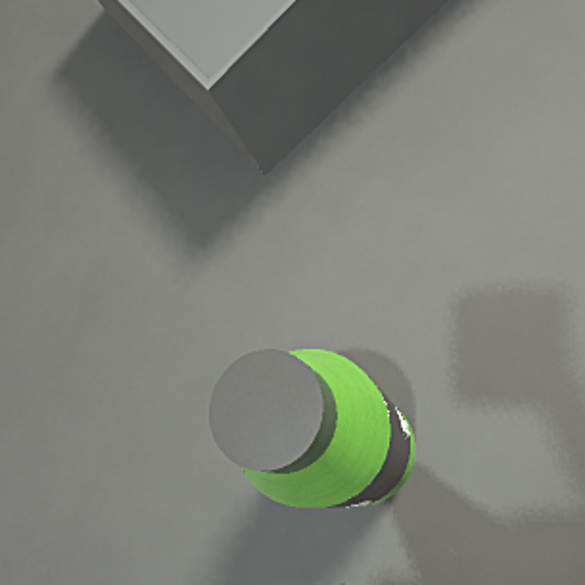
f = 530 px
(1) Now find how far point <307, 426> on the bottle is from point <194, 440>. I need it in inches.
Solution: 5.4
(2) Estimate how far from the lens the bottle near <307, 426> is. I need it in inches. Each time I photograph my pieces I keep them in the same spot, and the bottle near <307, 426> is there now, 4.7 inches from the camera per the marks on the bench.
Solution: 4.7
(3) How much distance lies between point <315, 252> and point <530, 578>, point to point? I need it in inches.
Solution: 6.3
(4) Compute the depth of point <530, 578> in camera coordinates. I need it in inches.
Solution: 7
